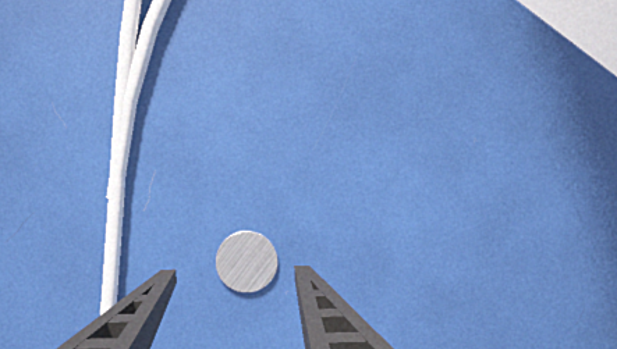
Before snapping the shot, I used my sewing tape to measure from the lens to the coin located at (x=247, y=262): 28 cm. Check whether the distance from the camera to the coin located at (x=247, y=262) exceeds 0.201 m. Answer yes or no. yes
